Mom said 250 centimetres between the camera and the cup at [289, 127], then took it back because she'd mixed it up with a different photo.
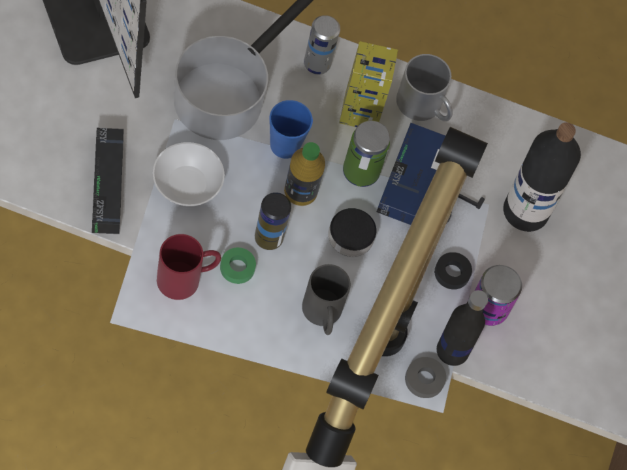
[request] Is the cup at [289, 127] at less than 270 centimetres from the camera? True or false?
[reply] False.
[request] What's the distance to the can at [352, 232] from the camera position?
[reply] 336 centimetres.
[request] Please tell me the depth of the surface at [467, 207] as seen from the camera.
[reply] 345 centimetres.
